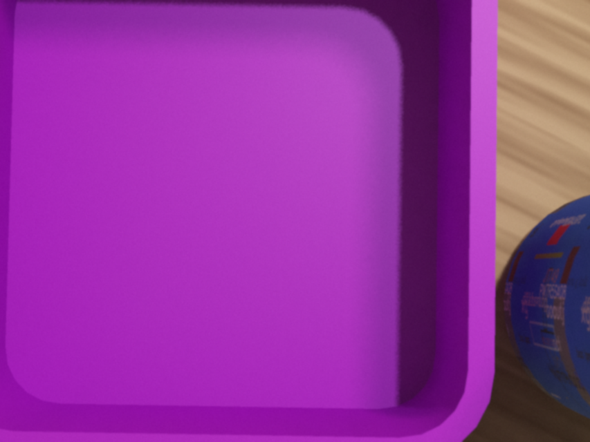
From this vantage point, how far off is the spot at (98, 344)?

13.4 inches

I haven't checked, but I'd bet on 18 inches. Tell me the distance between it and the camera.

13.4 inches

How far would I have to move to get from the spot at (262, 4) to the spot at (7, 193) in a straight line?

3.7 inches

